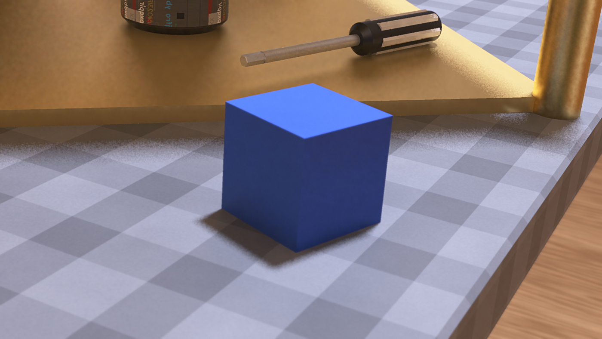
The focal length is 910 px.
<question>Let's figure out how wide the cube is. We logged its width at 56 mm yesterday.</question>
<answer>56 mm</answer>
